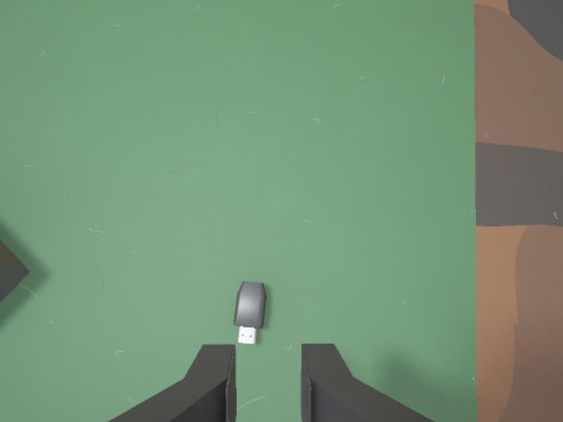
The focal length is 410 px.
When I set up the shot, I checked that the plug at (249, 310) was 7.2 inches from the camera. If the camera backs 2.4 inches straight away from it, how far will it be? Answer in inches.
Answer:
9.6 inches
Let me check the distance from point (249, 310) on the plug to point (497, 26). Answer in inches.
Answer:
approx. 7.9 inches
